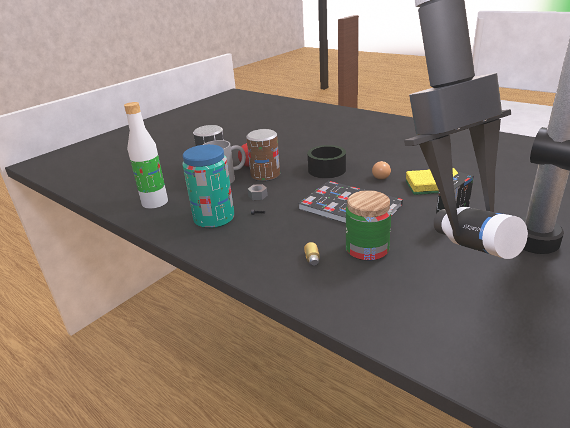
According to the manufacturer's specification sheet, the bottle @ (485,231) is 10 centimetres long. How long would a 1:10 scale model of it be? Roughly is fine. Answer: 1 centimetre.
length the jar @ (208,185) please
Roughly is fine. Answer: 17 centimetres.
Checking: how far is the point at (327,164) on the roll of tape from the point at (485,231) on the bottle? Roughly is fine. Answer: 64 centimetres.
